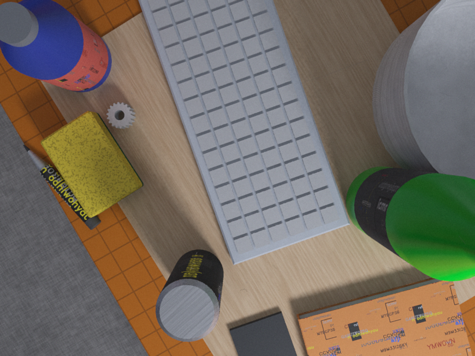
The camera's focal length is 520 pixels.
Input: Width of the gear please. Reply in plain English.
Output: Somewhere near 2.6 cm.
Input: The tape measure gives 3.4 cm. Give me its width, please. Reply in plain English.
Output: 3.4 cm, going by the figure you gave.
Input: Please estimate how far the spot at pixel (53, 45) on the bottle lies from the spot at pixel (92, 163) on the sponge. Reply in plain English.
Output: Straight line: 18.7 cm.
